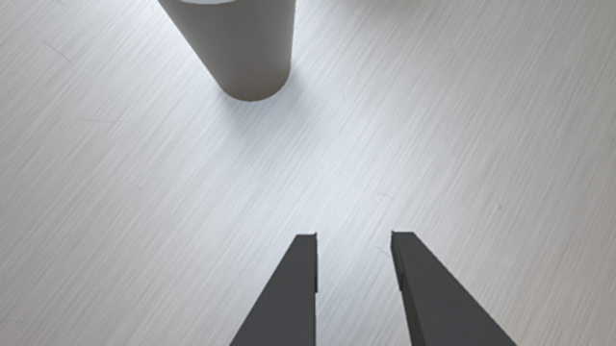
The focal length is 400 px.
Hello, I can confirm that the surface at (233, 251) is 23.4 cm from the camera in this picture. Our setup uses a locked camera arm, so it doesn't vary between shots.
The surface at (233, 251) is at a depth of 23.4 cm.
